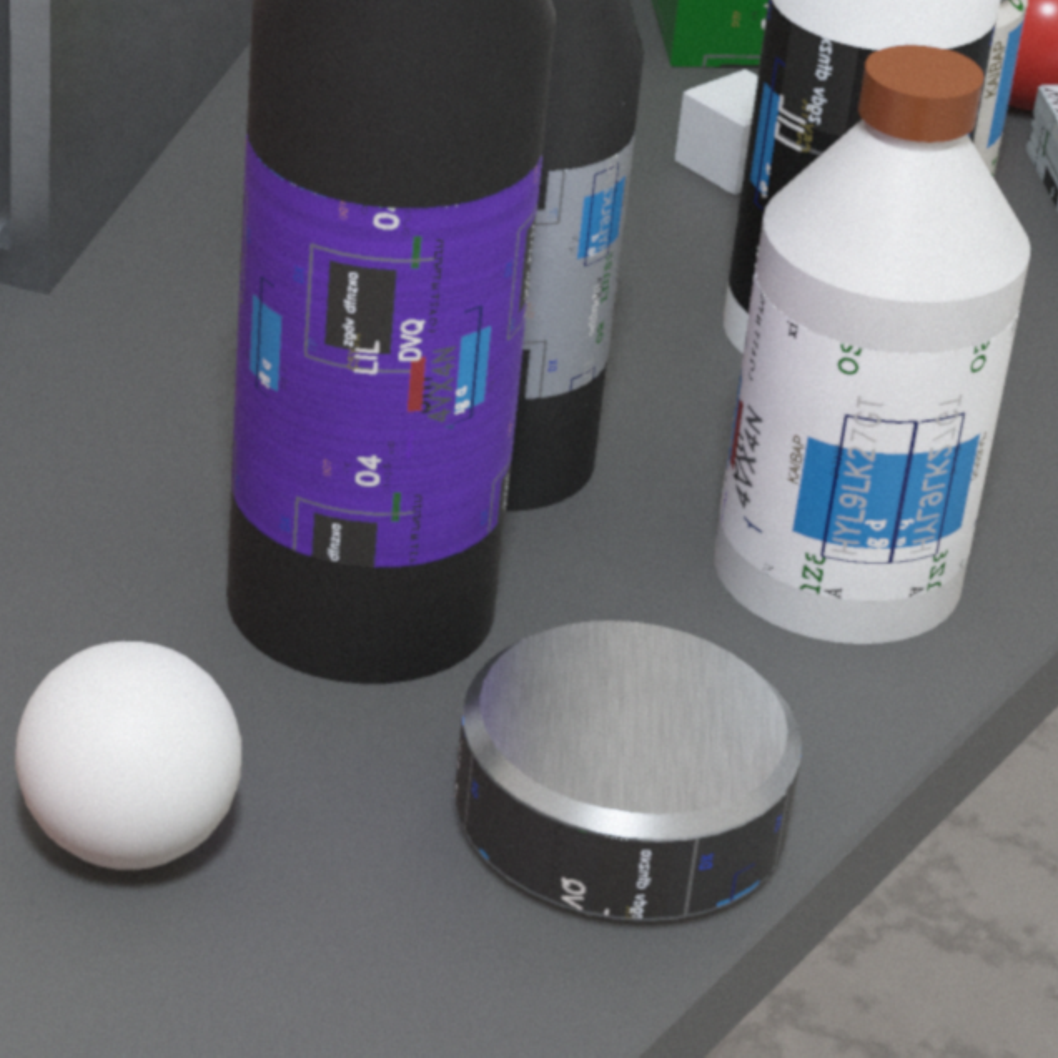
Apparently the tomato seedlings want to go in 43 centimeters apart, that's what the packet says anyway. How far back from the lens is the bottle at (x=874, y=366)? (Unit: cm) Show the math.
Real span: about 6.8 cm
Endpoints: (749, 318), (1005, 367)
Span in pixels = sqrt((1005 - 749)^2 + (367 - 318)^2) = 261 px
Focal length: about 3160 px
Depth = focal length * real span / span in pixels = 3160 * 6.8 / 261 = 82.3 cm
